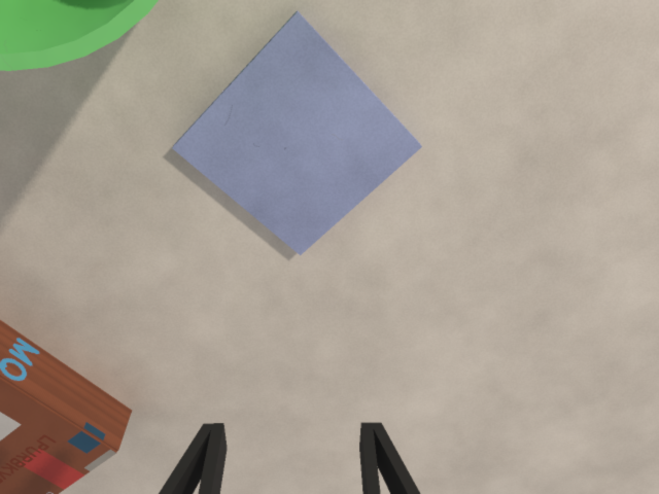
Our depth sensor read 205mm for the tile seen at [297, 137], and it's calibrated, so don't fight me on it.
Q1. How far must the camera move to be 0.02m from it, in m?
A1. 0.185m.

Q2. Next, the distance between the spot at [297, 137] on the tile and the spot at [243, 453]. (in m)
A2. 0.183m.

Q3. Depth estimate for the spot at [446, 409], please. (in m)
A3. 0.289m.

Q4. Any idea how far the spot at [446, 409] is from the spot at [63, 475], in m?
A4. 0.194m.

